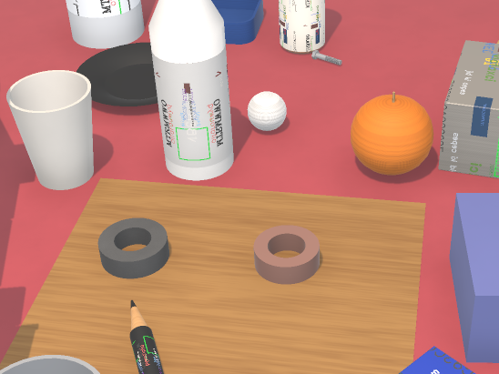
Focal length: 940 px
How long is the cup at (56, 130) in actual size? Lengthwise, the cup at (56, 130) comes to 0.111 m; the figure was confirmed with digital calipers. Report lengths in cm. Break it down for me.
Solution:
True size ≈ 11.1 cm (your figure)
Answer: 11.1 cm
